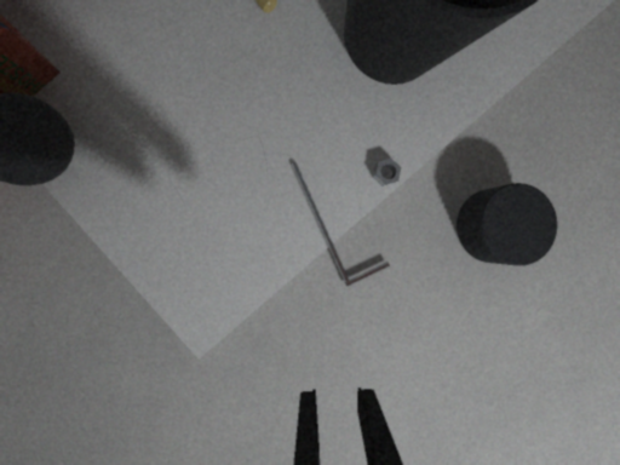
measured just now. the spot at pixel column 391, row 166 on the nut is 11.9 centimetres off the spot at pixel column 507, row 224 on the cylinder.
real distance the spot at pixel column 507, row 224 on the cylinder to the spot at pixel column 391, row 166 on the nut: 11.9 centimetres
